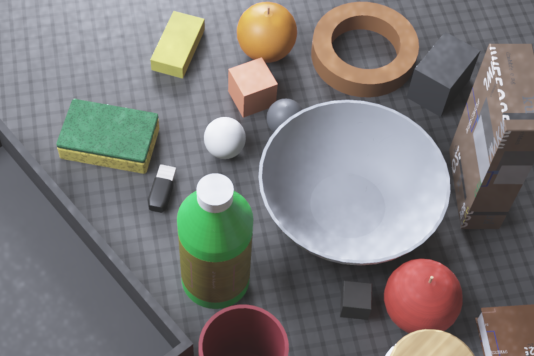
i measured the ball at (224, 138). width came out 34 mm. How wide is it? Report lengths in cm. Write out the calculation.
Physical size ≈ 3.4 cm (as stated)
Answer: 3.4 cm
